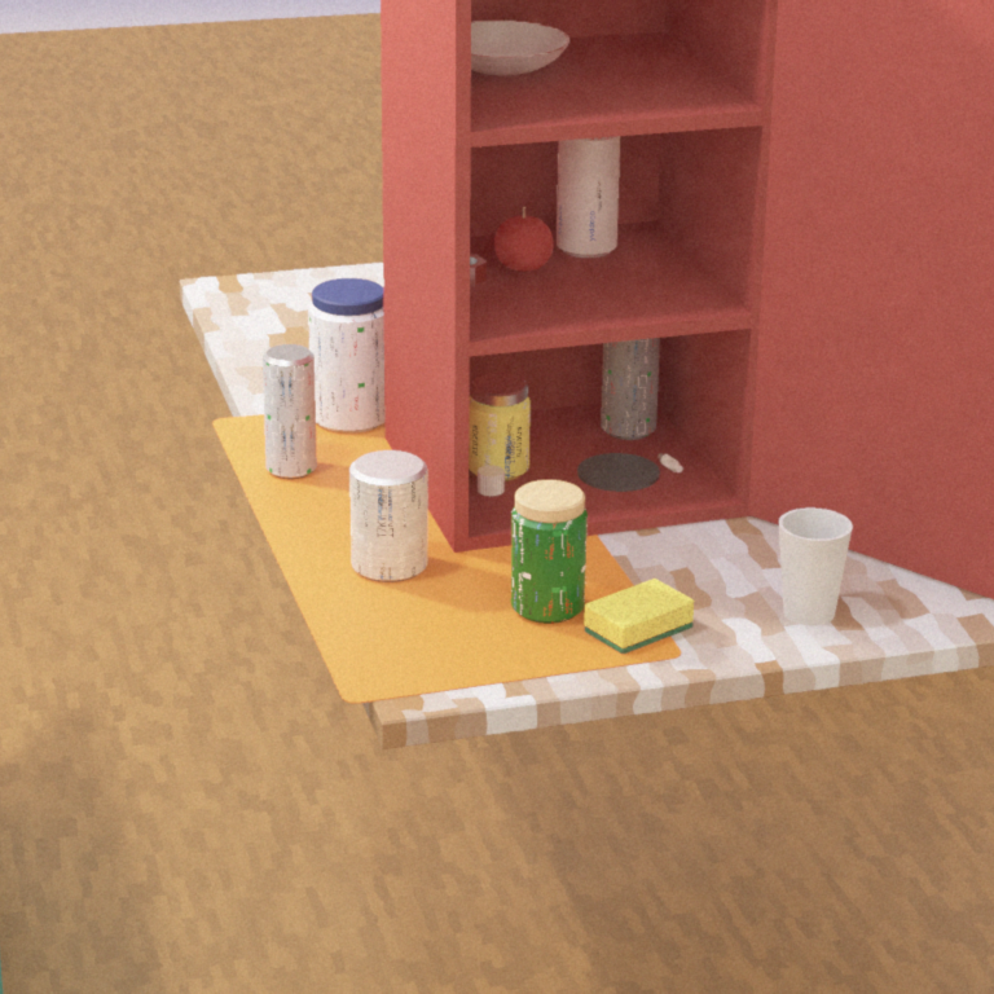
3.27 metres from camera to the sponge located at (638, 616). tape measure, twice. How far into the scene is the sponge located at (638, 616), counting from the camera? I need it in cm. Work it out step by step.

Distance from the camera ≈ 327.0 cm (your figure)
So the depth is 327.0 cm.
